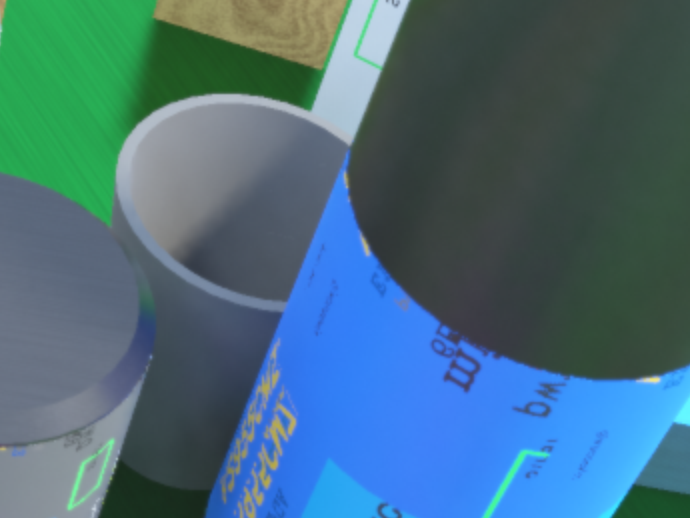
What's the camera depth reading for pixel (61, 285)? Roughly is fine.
I'd say 36 centimetres.

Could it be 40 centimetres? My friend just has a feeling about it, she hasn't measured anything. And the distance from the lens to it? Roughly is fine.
I'd say 36 centimetres.

